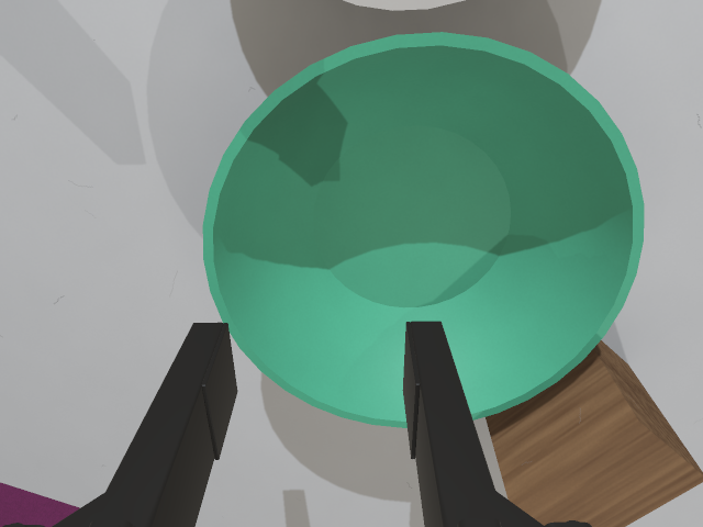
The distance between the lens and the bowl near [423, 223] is 18.6 centimetres.
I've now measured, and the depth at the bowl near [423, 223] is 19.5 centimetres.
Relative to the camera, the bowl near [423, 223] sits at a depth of 19.5 centimetres.
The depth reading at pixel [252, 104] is 18.1 centimetres.
